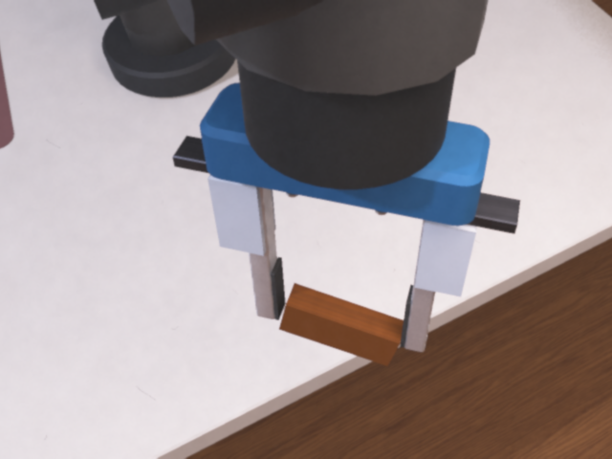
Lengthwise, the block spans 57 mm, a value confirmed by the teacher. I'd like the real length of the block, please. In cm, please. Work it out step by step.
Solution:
True size = 5.7 cm (given)
So the length is 5.7 cm.
